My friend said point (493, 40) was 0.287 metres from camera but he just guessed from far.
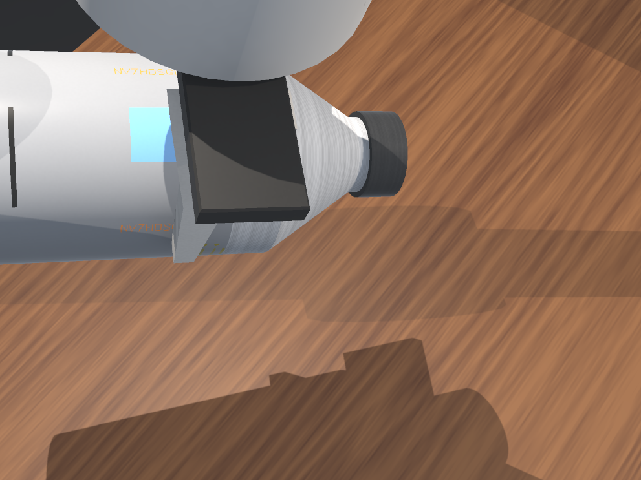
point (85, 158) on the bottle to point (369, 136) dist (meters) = 0.096
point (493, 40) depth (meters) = 0.583
